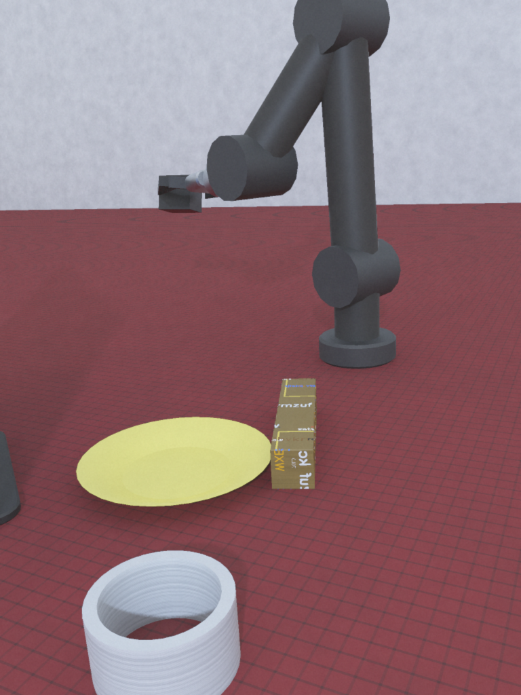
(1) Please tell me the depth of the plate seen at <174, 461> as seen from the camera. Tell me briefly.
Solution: The scene depth at the plate seen at <174, 461> is 0.669m.
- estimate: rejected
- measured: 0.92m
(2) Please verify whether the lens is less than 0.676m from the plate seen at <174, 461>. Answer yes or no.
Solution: no
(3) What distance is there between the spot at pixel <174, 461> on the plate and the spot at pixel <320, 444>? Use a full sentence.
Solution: The spot at pixel <174, 461> on the plate and the spot at pixel <320, 444> are 0.216m apart.
